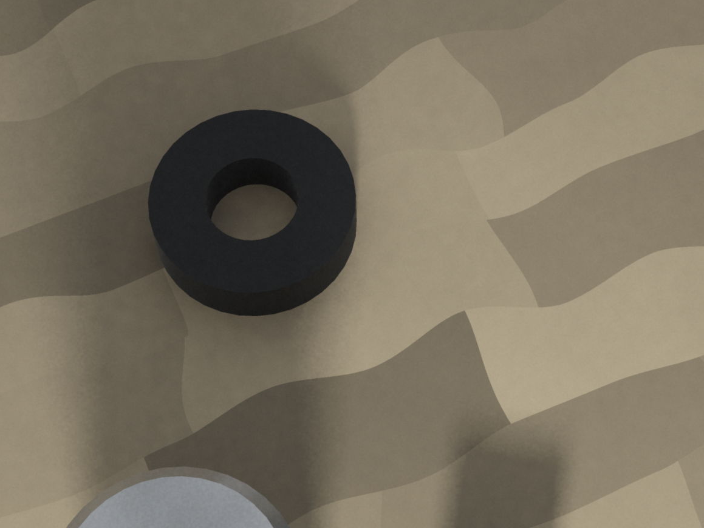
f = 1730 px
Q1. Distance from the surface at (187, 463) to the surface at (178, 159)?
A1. 10.6 centimetres

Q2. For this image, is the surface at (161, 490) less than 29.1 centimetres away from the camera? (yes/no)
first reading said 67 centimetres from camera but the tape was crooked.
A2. no

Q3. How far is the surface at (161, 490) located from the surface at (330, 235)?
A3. 16.6 centimetres

